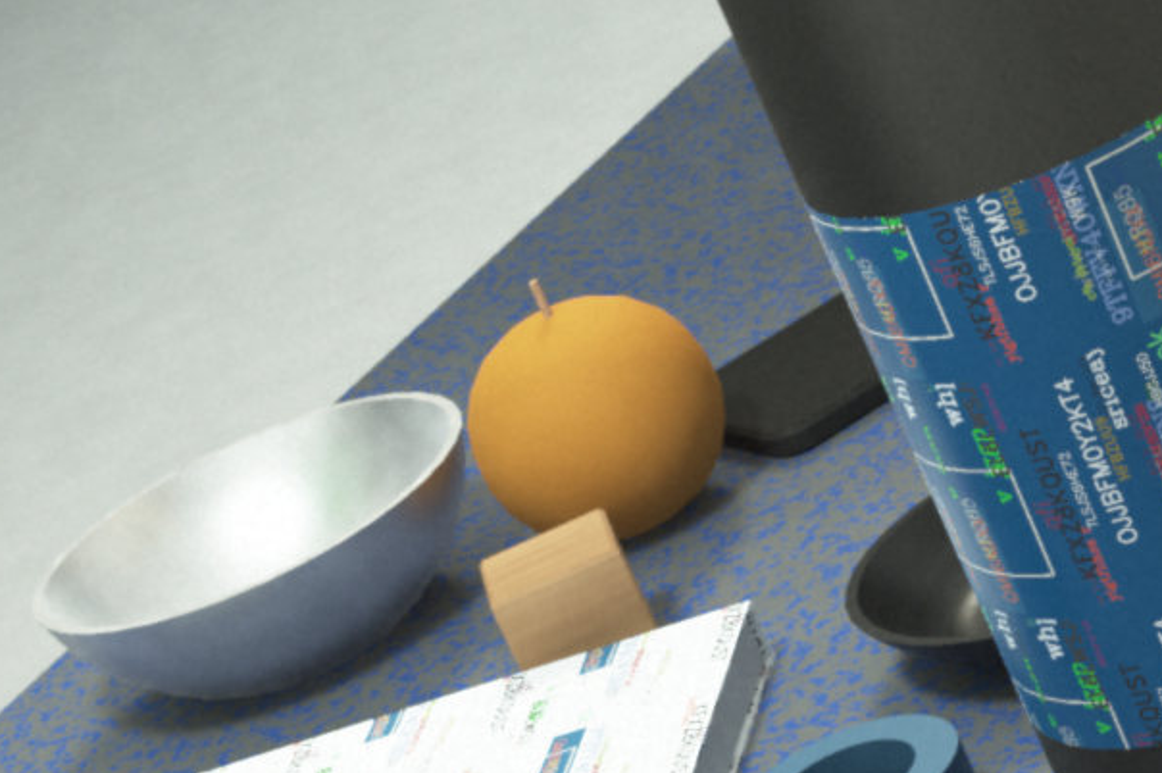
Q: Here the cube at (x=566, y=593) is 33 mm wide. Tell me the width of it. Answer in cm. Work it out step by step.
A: True span = 3.3 cm (from the question)
So the width is 3.3 cm.
